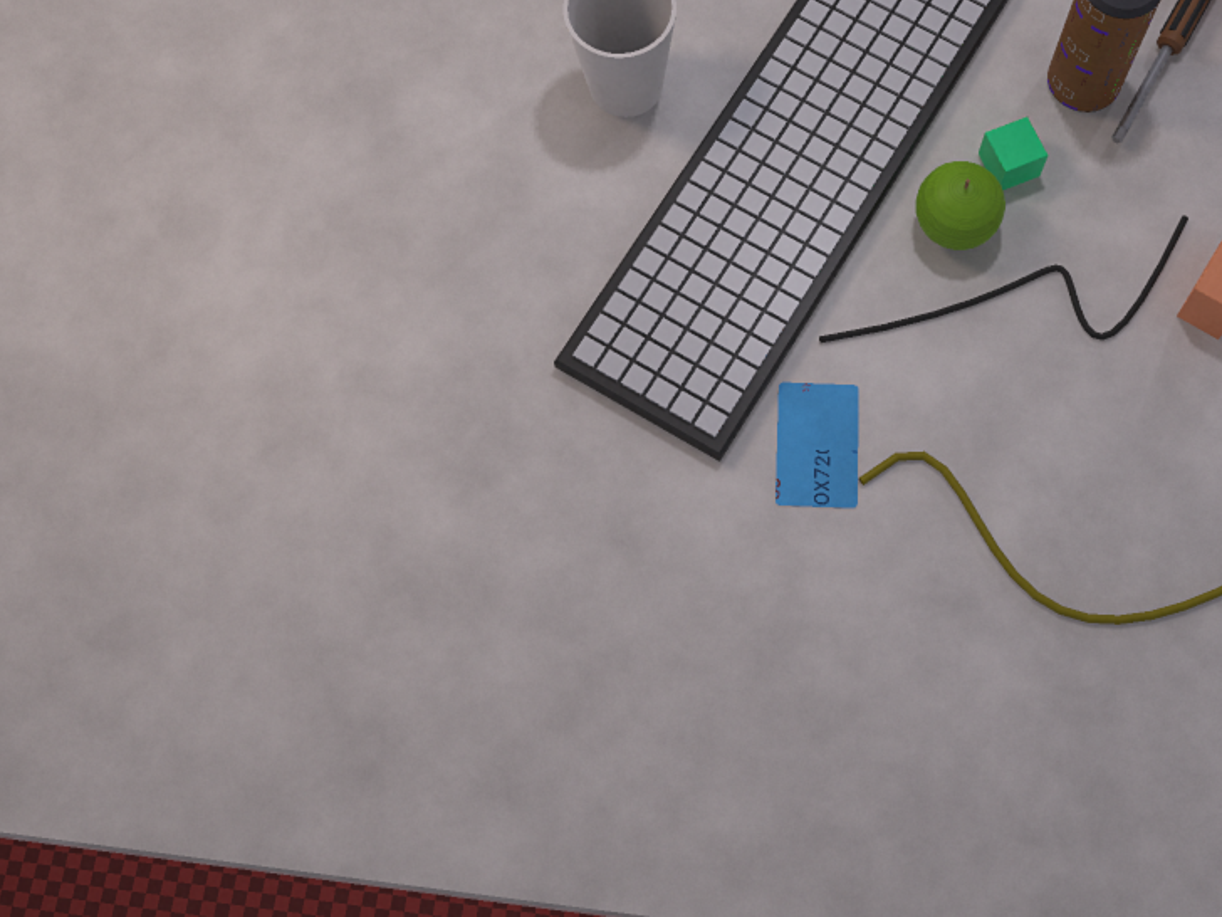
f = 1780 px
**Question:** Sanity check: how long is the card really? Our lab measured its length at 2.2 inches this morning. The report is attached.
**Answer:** 2.2 inches

